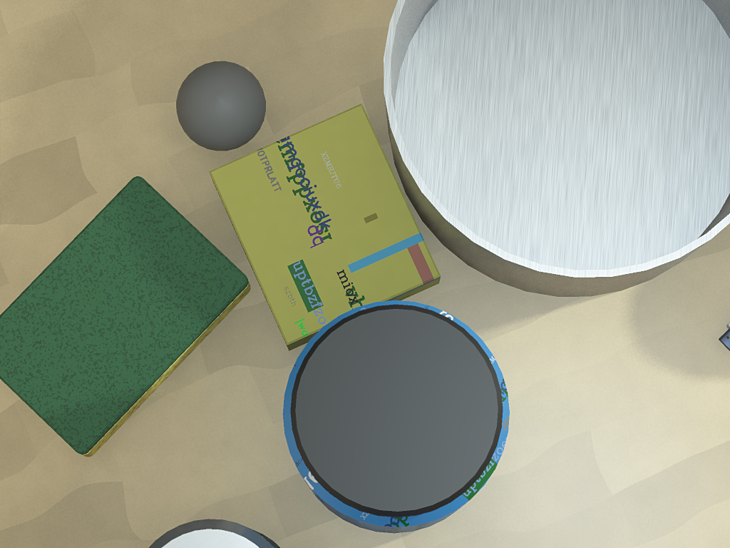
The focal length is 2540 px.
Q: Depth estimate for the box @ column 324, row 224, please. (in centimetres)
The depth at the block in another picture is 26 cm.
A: 111.1
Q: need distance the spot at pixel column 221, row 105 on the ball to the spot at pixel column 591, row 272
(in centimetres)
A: 18.3
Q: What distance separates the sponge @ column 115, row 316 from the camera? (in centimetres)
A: 110.6
